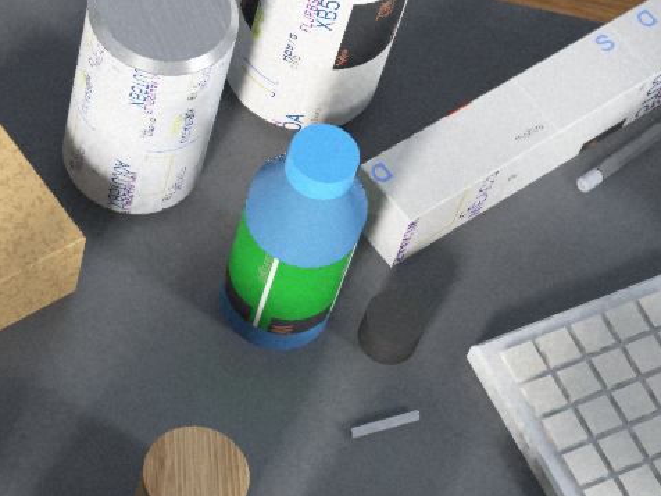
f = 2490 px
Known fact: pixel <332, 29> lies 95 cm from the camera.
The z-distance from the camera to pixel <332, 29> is 95 cm.
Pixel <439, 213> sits 97.4 cm from the camera.
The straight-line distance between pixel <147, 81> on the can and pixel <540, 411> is 19.8 cm.
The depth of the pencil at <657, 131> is 104.1 cm.
